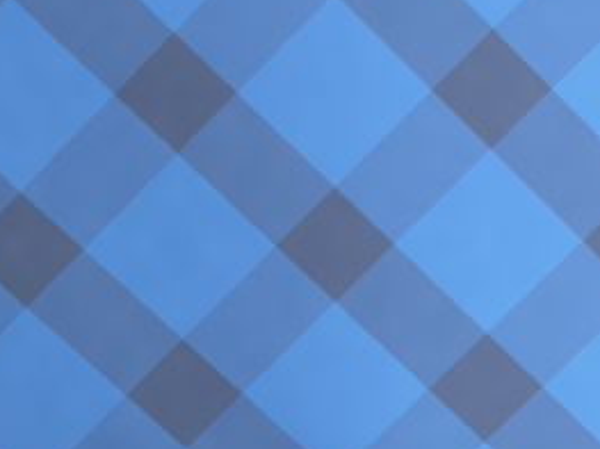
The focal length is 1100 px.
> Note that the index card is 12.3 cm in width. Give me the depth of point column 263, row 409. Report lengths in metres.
roughly 0.126 m
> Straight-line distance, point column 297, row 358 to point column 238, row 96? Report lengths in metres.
roughly 0.03 m
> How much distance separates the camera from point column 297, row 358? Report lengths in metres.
roughly 0.124 m
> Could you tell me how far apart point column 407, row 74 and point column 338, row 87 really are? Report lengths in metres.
roughly 0.007 m
